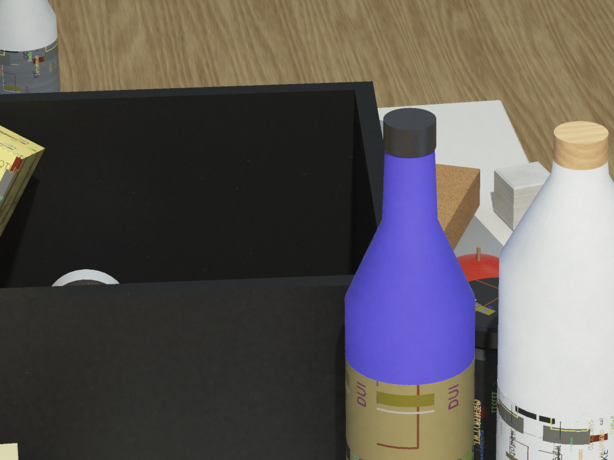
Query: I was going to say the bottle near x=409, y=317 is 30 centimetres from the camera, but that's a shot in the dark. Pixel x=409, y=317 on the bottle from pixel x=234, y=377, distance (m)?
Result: 0.15
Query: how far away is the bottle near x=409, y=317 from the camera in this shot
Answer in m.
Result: 1.69
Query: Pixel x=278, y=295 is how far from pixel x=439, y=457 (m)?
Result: 0.14
